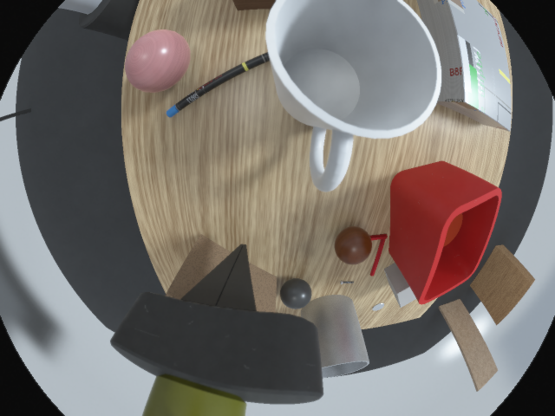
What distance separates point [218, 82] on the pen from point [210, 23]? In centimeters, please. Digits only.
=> 6.9
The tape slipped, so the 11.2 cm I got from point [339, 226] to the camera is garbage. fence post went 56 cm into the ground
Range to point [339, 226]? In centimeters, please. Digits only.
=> 19
